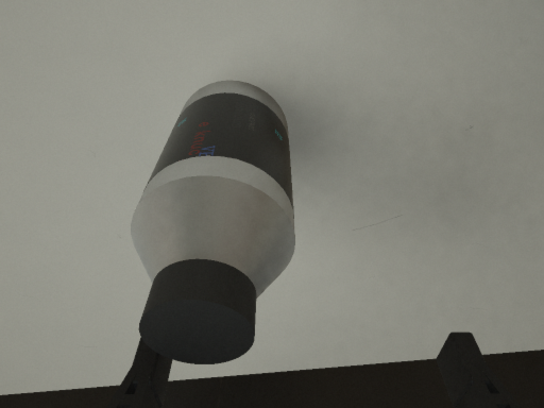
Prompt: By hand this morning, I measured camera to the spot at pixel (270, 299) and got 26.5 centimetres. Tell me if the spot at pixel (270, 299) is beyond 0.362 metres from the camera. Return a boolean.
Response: false

